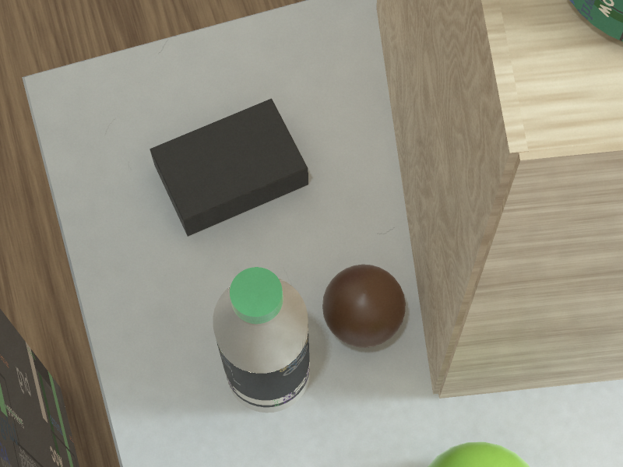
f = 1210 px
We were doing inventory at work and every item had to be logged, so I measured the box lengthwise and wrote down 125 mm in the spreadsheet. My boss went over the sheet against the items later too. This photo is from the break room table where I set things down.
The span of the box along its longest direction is 125 mm.
